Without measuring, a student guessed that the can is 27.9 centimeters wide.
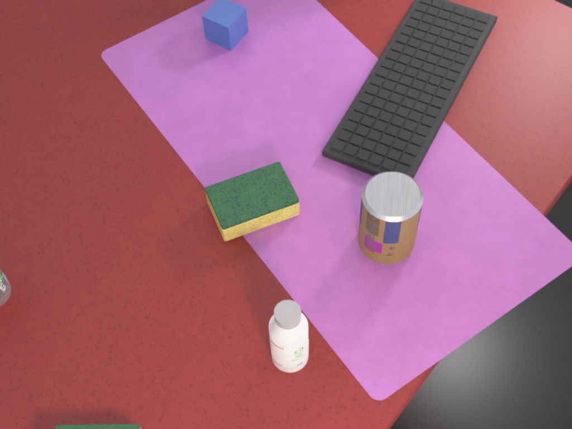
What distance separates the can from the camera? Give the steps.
Actual size ~ 7.1 cm
Opposite edges: (360, 215), (419, 220)
Size in pixels = sqrt((419 - 360)**2 + (220 - 215)**2) = 59 px
Focal length ~ 820 px
Depth = focal length * actual size / size in pixels = 820 * 7.1 / 59 = 98.7 cm
